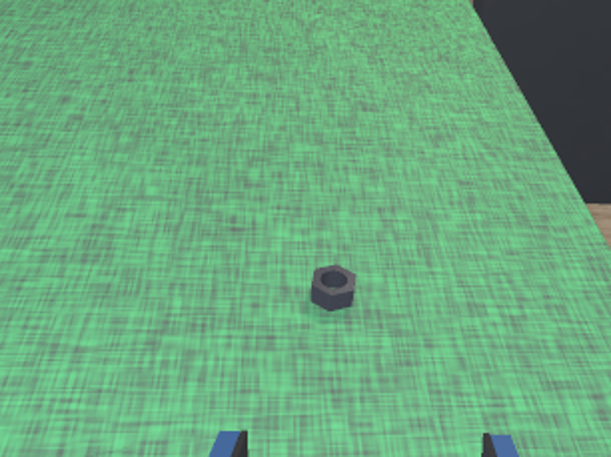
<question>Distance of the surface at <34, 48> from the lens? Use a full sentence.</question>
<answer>In camera coordinates, the surface at <34, 48> has a depth of 51.8 cm.</answer>
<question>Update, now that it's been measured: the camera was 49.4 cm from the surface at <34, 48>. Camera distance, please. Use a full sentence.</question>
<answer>The depth of the surface at <34, 48> is 49.4 cm.</answer>
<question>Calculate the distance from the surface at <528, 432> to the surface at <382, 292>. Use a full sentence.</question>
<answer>From the surface at <528, 432> to the surface at <382, 292> it is 9.1 cm.</answer>
